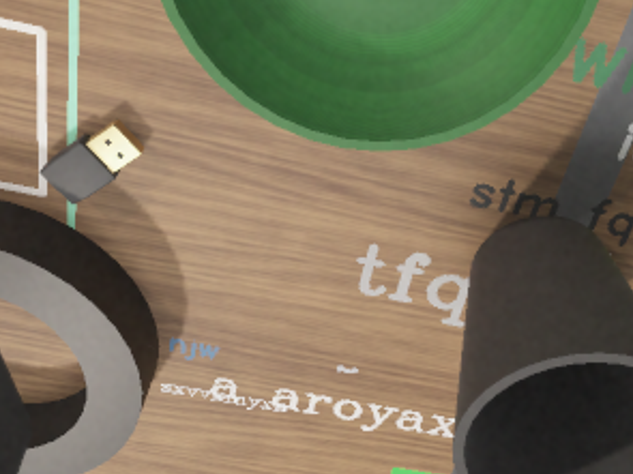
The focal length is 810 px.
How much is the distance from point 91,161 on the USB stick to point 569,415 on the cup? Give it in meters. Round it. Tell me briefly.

Around 0.17 metres, point to point.

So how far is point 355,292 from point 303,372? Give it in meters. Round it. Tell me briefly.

Around 0.04 metres, point to point.

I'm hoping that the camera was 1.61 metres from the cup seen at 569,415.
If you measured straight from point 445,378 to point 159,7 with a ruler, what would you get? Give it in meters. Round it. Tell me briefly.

Approximately 0.16 metres.

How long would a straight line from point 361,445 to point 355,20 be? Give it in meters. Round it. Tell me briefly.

Close to 0.18 metres.

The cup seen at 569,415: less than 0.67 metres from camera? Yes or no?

yes

